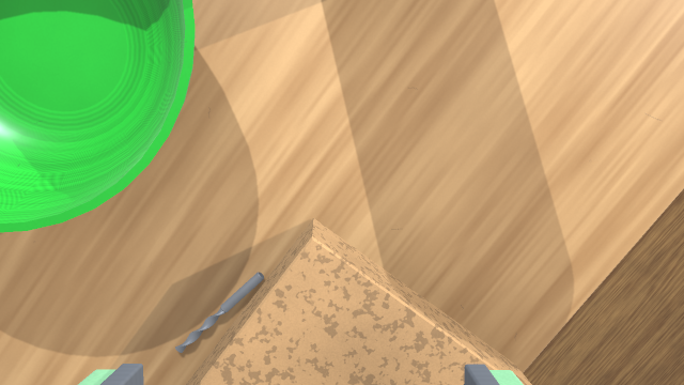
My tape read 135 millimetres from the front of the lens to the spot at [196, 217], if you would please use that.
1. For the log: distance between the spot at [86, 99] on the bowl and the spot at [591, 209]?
172 millimetres
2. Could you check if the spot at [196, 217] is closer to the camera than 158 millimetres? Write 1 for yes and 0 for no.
1
